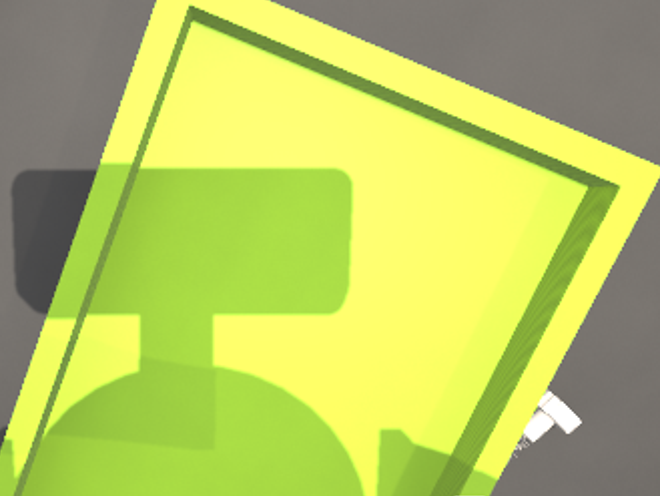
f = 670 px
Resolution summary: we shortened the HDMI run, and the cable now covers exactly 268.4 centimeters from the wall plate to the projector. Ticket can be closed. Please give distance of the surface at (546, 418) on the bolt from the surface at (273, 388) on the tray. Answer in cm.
Close to 7.6 centimetres.
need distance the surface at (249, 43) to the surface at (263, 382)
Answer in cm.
Somewhere around 9.2 centimetres.
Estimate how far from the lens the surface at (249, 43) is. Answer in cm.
About 18.2 centimetres from the camera.
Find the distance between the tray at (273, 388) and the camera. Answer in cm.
It's about 19.2 centimetres away.
